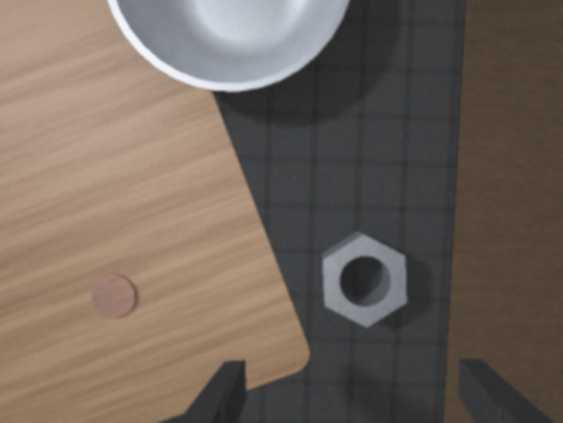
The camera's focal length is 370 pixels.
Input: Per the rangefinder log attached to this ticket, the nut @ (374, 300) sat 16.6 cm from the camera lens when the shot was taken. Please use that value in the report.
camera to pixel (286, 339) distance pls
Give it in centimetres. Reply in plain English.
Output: That's 18.3 cm.
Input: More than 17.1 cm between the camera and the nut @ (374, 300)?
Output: No.
